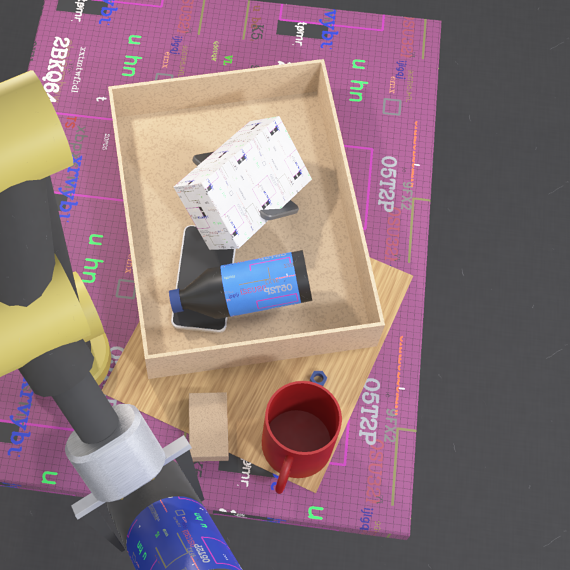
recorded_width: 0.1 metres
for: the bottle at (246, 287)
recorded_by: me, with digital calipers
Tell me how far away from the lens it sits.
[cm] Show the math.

True span ~ 10.0 cm, as given
Endpoints: (234, 263), (243, 314)
Span in the image = sqrt((243 - 234)**2 + (314 - 263)**2) = 52 px
Focal length ~ 1110 px
Distance = focal length * true span / span in the image = 1110 * 10.0 / 52 = 213.5 cm
